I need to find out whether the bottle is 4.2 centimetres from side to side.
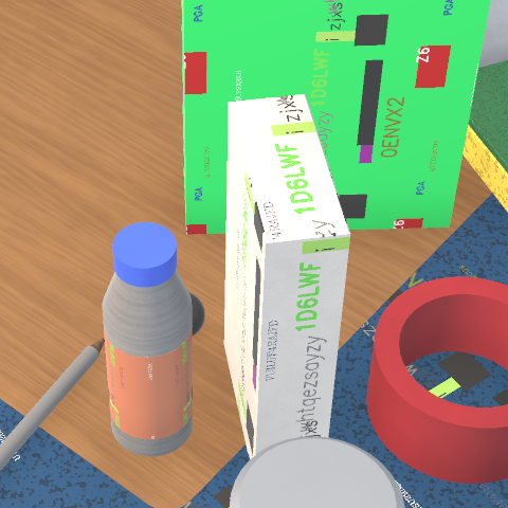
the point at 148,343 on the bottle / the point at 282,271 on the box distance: 9.2 centimetres
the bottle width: 4.3 centimetres
